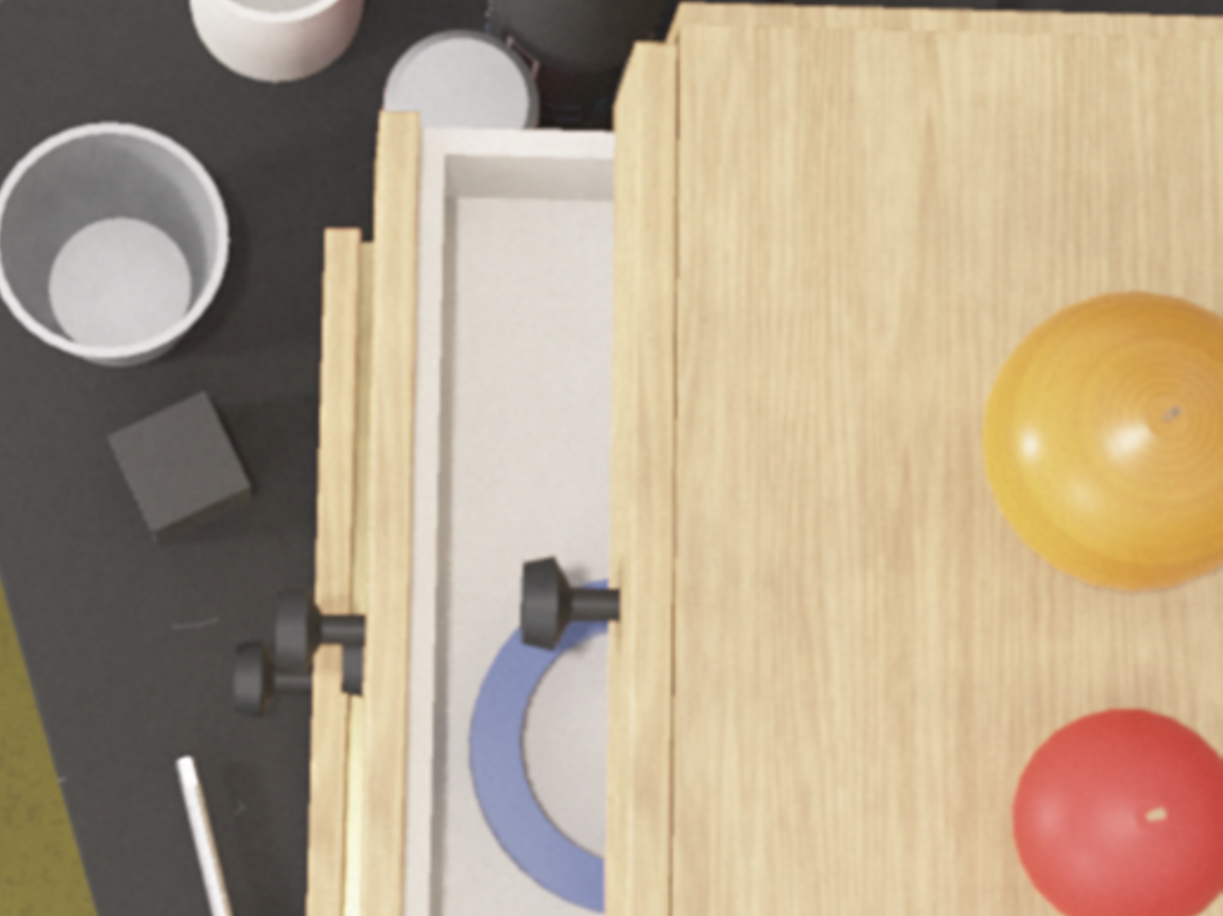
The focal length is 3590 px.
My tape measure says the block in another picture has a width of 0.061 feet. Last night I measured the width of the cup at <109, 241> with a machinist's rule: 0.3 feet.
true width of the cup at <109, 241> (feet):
0.3
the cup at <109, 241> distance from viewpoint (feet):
4.7
